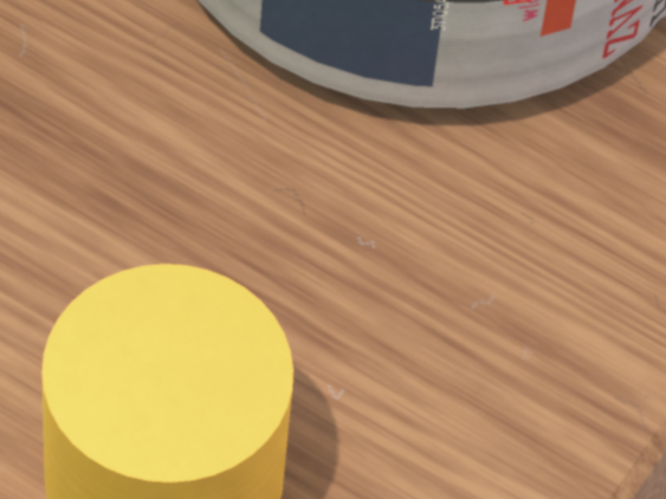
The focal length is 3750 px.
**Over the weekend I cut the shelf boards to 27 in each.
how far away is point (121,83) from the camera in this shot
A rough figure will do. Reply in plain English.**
The camera is separated from point (121,83) by 19 in.

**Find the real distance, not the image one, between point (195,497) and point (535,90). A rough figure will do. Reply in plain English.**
The 3D distance between point (195,497) and point (535,90) comes to 3 in.

